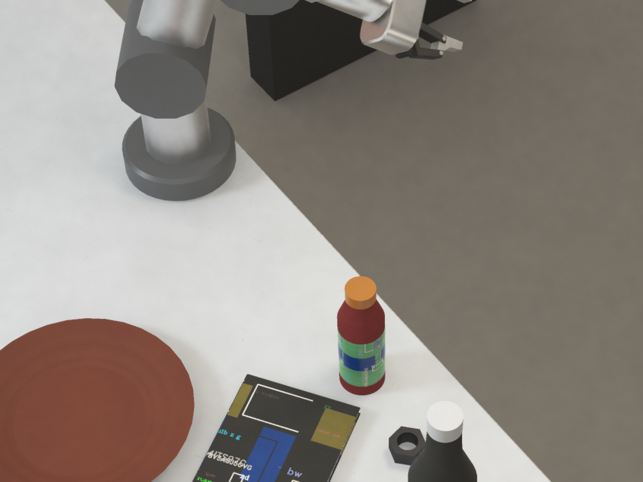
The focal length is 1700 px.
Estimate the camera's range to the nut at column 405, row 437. Measured from the camera, the nut at column 405, row 437 is 165 centimetres away.
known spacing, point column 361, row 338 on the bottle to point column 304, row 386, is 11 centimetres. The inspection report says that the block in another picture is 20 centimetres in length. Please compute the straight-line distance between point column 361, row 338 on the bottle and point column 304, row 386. Straight-line distance, point column 361, row 338 on the bottle to point column 304, row 386: 11 centimetres.
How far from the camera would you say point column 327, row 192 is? Point column 327, row 192 sits 281 centimetres from the camera.
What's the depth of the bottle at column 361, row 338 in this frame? Measured from the camera, the bottle at column 361, row 338 is 162 centimetres away.
